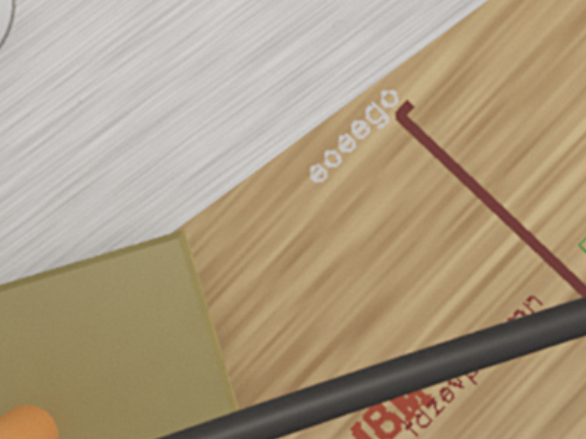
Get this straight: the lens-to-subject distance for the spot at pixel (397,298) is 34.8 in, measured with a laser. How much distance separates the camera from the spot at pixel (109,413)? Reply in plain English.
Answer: The camera is 34.3 in from the spot at pixel (109,413).
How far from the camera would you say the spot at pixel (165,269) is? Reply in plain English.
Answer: Depth: 34.3 in.
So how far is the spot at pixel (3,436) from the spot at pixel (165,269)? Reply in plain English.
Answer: It comes to 4 in.
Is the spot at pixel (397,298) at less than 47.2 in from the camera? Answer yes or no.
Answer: Yes.
